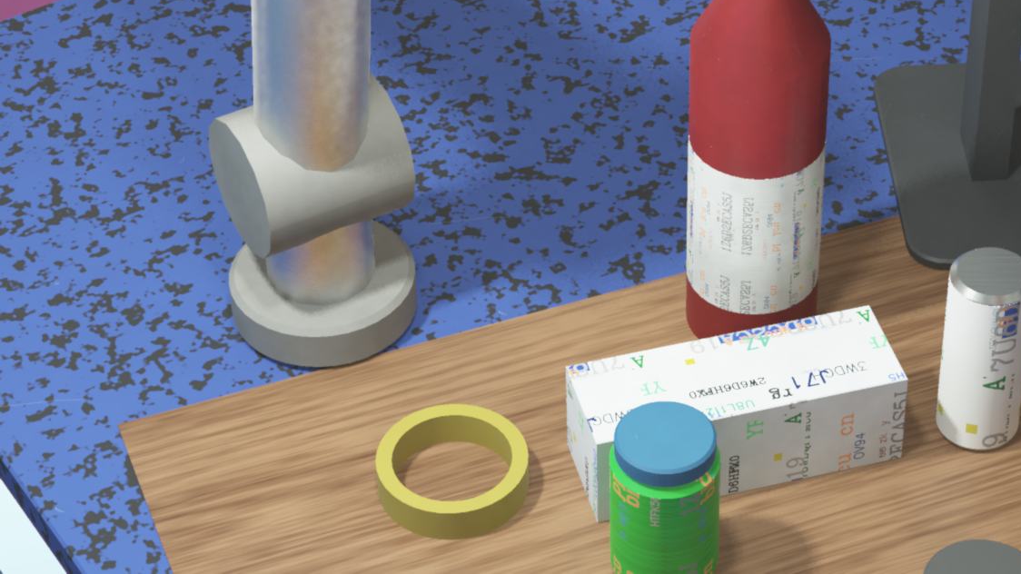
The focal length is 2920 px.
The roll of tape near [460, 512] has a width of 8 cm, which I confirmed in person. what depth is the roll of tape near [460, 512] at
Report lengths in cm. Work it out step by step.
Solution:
Actual size = 8.0 cm, as given
Opposite edges: (377, 471), (528, 471)
Size in the image = 528 - 377 = 151 px
Distance = focal length · actual size / size in the image = 2920 · 8.0 / 151 = 154.7 cm
